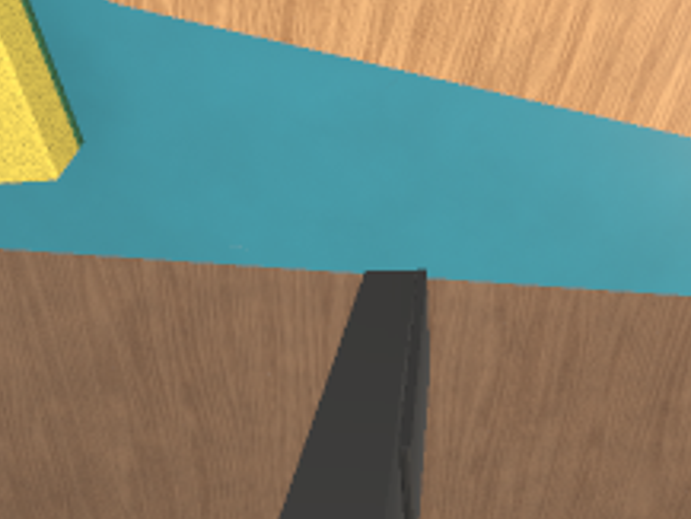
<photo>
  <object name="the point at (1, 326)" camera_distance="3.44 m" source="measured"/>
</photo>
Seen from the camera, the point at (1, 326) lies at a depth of 3.44 m.
